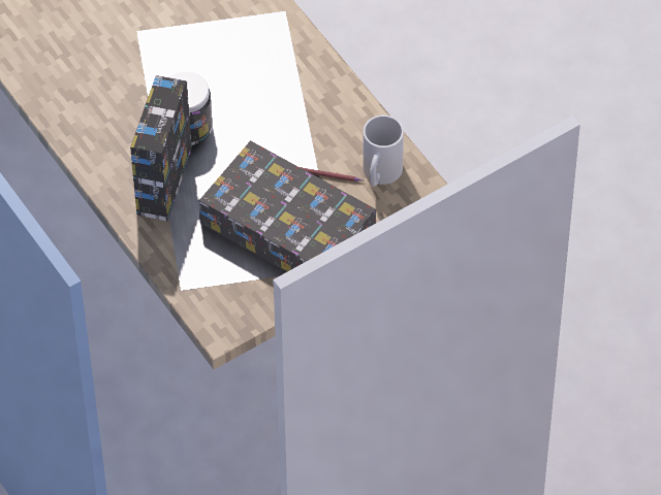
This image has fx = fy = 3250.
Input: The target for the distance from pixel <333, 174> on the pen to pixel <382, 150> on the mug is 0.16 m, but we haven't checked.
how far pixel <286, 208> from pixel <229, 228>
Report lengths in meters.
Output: 0.1
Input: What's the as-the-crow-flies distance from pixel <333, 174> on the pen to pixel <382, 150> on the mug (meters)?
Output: 0.12
